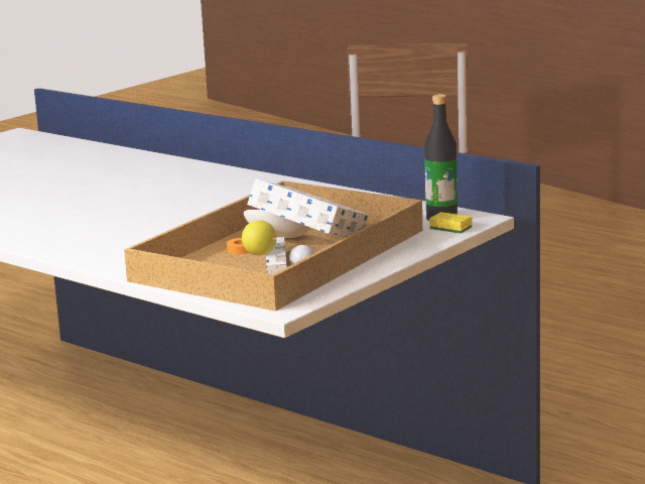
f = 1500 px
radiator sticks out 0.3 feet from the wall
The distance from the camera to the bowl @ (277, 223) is 11.2 feet.
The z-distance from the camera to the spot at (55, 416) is 14.6 feet.
